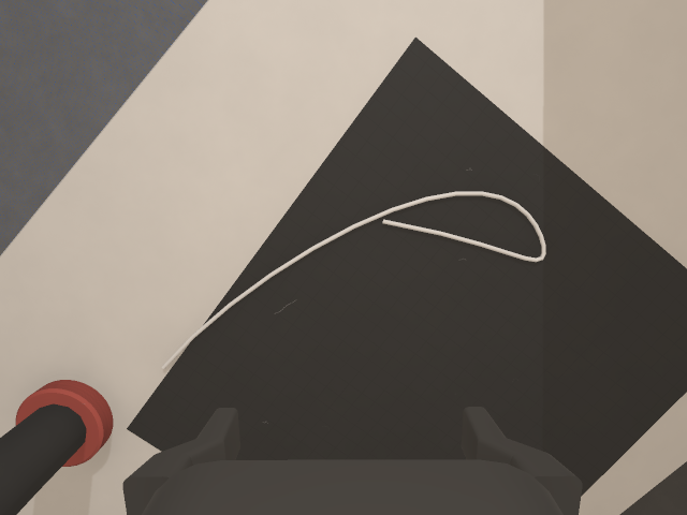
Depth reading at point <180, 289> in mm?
409

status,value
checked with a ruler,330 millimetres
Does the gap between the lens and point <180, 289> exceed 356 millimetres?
No

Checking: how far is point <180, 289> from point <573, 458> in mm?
371

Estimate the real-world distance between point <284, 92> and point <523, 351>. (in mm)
283

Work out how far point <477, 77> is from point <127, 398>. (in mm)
385

